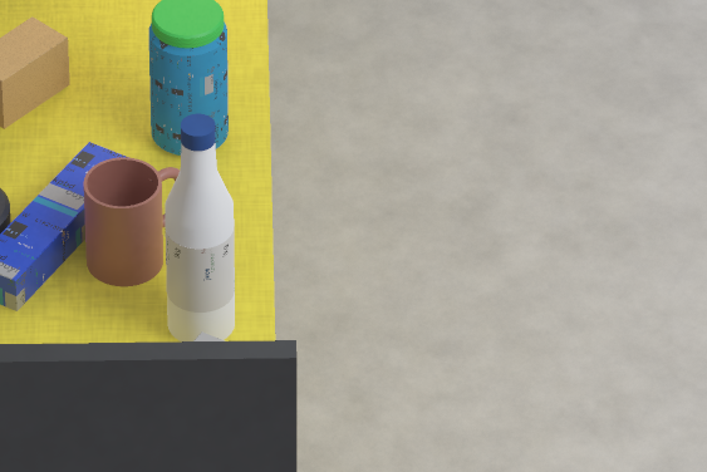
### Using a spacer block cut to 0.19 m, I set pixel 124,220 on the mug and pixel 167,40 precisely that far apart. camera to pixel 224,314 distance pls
It's 4.32 m away.

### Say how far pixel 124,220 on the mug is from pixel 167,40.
Straight line: 0.19 m.

